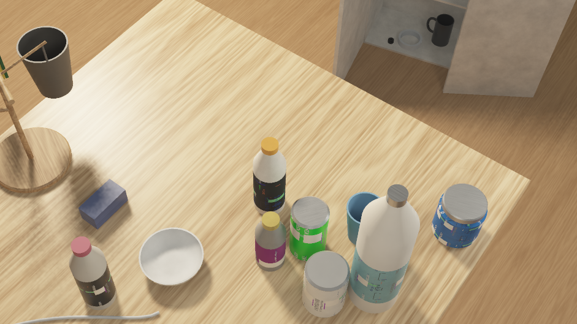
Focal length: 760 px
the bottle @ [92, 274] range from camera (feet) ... 4
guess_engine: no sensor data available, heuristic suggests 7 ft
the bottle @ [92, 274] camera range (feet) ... 4
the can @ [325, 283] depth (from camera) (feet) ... 4
